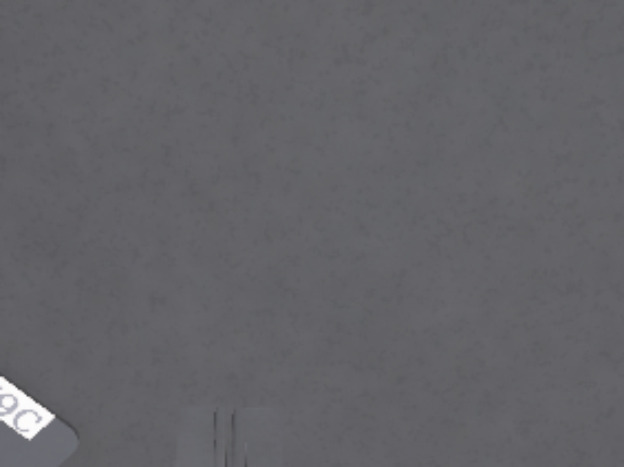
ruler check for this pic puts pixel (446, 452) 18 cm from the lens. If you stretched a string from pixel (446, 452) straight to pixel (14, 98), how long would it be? 9.3 cm
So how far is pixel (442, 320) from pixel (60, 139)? 6.6 cm
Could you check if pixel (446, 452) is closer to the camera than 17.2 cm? no
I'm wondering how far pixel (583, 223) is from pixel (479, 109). 2.5 cm
